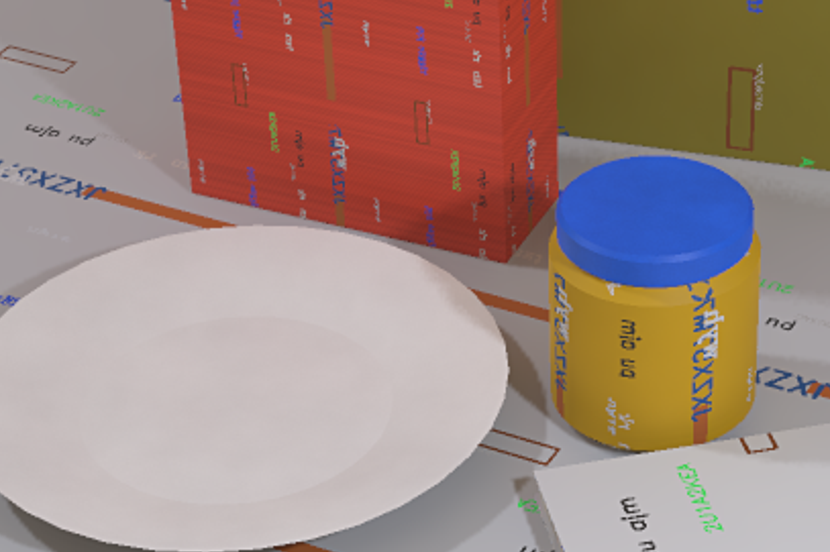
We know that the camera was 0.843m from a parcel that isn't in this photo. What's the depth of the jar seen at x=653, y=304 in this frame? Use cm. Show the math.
True size ≈ 12.0 cm
Edge pixels: (654, 155), (654, 451)
Size in the image = 451 − 155 = 296 px
Focal length ≈ 2600 px
Distance from the camera = focal length × true size / size in the image = 2600 × 12.0 / 296 = 105.4 cm
